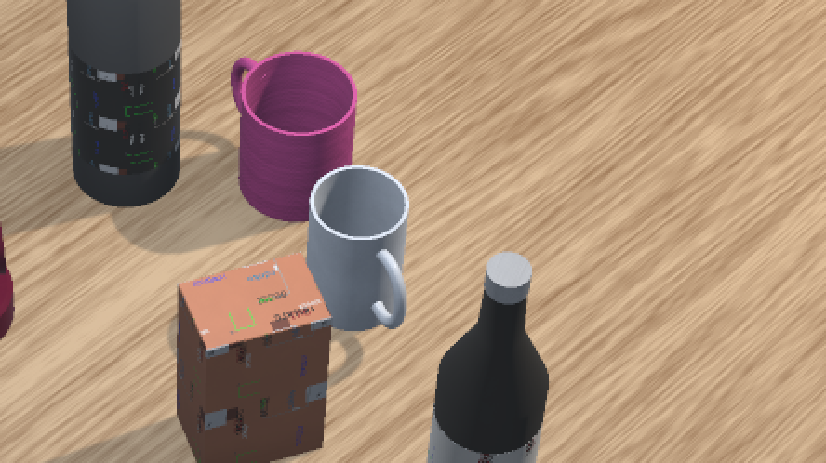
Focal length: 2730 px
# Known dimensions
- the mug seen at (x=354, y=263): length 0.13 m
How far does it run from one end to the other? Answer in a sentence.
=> It's 0.13 m long.
